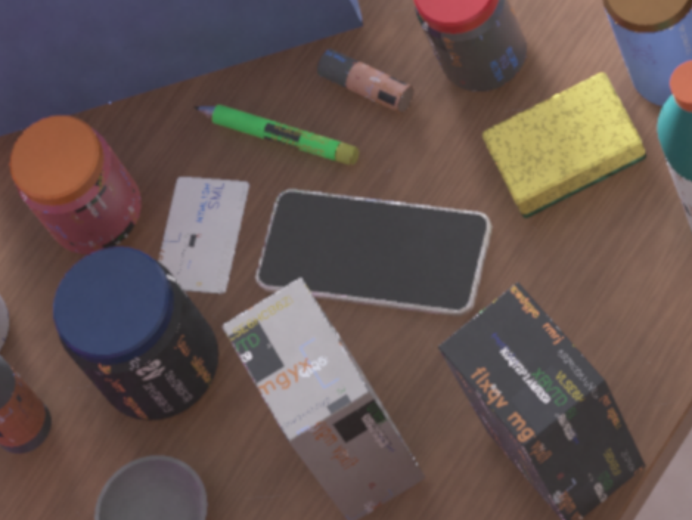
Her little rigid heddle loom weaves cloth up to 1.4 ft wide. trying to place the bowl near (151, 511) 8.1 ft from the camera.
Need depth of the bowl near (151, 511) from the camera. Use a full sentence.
The depth of the bowl near (151, 511) is 7.3 ft.
